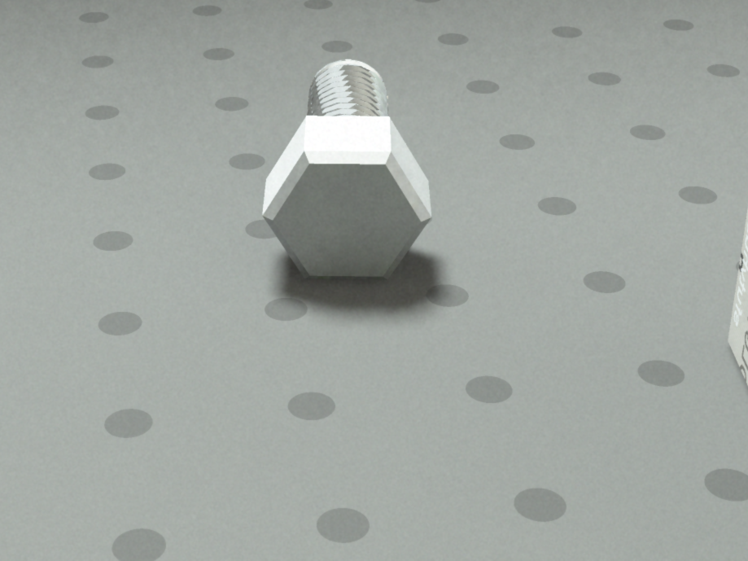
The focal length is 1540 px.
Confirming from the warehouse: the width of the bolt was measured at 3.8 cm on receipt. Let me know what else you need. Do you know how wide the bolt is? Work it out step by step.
Real size ≈ 3.8 cm (as stated)
No estimate is needed, so the answer is 3.8 cm.
